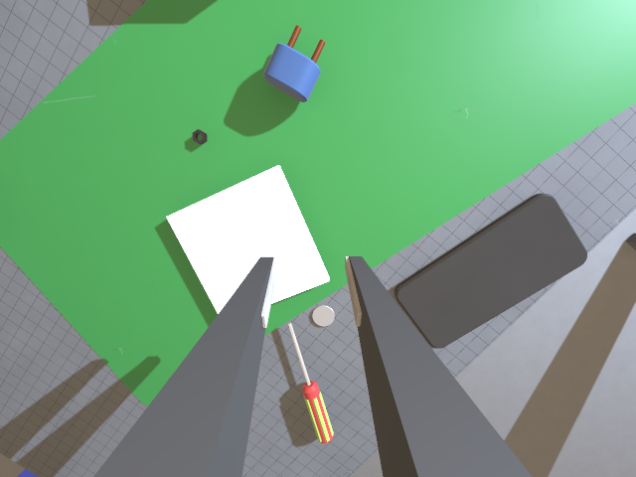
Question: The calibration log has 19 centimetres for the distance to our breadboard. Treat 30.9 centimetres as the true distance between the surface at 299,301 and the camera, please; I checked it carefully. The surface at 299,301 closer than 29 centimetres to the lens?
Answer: No

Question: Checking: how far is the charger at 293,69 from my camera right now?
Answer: 23.5 centimetres

